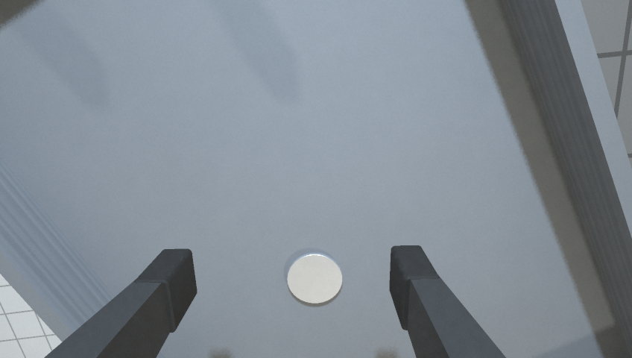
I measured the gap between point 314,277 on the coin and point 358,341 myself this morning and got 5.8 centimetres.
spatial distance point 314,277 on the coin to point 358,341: 5.8 centimetres.
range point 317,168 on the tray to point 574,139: 13.1 centimetres.
